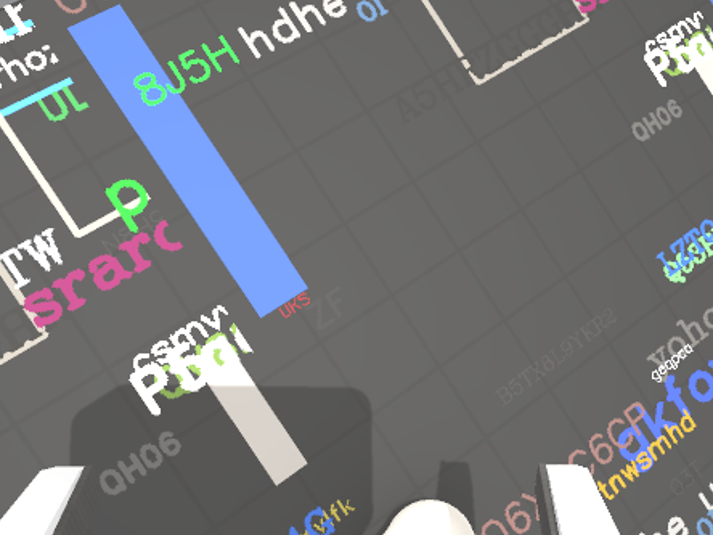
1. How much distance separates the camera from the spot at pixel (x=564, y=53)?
Roughly 22.1 cm from the viewpoint.
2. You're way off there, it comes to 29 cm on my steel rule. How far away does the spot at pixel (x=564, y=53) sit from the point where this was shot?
29 cm, going by the figure you gave.
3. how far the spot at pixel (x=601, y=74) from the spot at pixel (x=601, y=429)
14.9 cm
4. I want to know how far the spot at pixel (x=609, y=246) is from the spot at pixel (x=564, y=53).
8.4 cm
